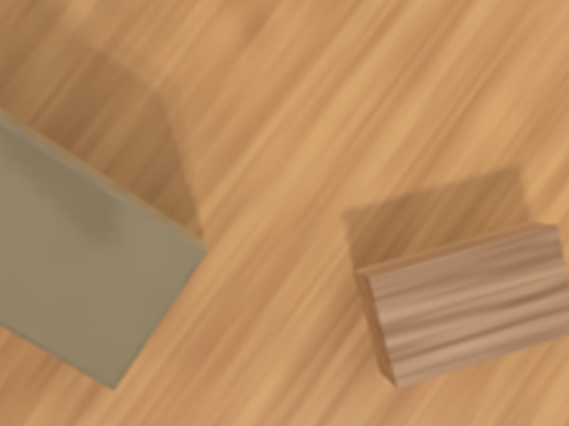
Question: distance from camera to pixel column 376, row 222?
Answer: About 28.2 centimeters

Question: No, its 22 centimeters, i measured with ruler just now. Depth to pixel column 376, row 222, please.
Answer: 22 centimeters

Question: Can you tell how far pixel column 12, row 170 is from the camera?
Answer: About 16.5 centimeters

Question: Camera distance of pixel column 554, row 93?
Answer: About 22.4 centimeters

